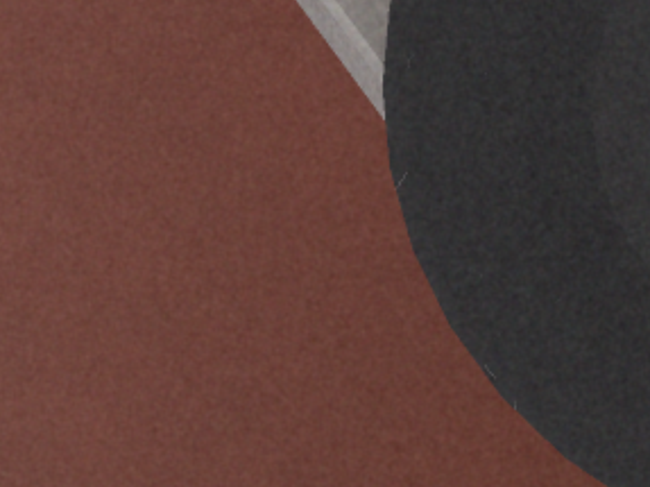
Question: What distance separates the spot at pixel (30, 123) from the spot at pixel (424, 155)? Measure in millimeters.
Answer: Straight-line distance, the spot at pixel (30, 123) to the spot at pixel (424, 155): 901 mm.

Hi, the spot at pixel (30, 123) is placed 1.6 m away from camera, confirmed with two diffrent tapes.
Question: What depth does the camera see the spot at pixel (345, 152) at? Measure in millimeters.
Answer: The depth of the spot at pixel (345, 152) is 1593 mm.

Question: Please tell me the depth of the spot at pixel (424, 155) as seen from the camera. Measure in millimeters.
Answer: Measured from the camera, the spot at pixel (424, 155) is 710 mm away.

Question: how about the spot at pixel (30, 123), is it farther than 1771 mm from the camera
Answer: No

